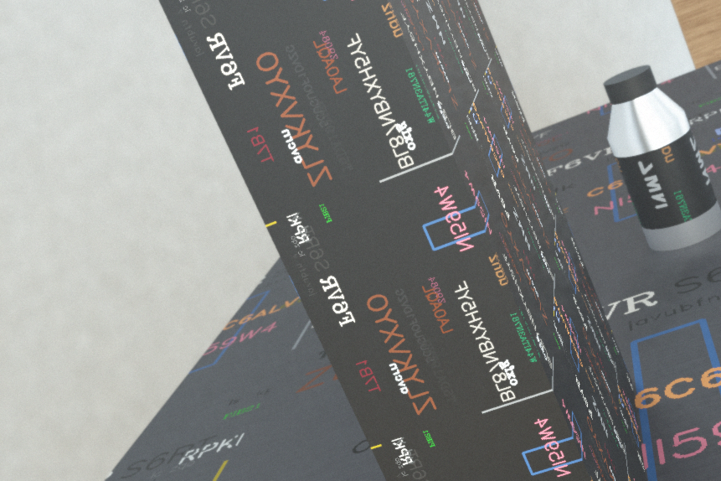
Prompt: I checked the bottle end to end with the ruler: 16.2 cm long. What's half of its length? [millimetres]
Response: 81 mm

